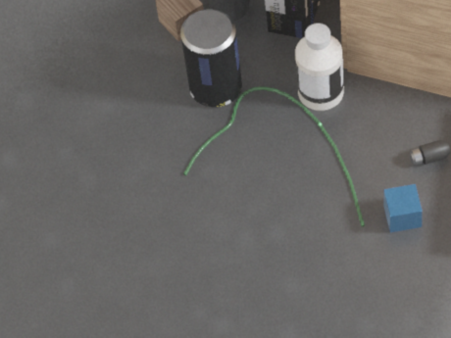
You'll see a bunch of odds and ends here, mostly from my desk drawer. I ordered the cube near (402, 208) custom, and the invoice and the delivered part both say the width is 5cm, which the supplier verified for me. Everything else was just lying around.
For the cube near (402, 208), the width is 5cm.
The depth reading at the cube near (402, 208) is 264cm.
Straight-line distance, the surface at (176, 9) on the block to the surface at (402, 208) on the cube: 50cm.
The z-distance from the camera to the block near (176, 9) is 285cm.
